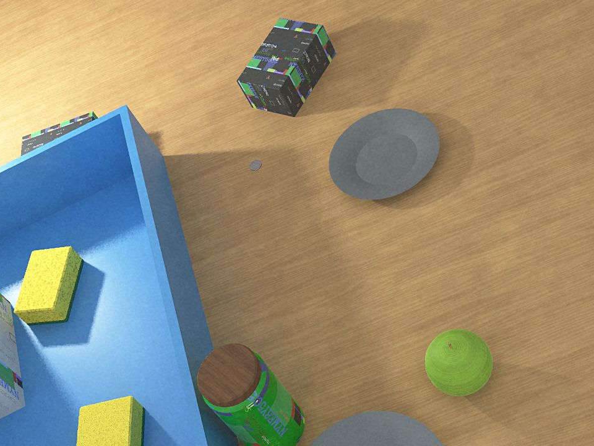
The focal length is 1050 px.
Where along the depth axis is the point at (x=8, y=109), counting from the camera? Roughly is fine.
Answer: The camera is 1.79 metres from the point at (x=8, y=109).
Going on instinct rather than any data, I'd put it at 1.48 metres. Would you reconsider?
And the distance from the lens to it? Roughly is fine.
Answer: That's 1.79 metres.
